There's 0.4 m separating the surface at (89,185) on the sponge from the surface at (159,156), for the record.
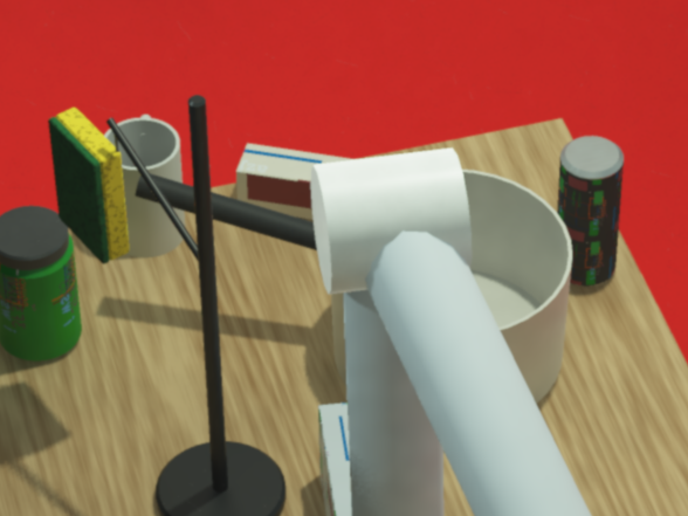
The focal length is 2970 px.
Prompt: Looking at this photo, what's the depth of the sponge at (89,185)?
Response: 2.9 m

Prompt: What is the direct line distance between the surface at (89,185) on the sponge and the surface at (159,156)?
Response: 0.4 m

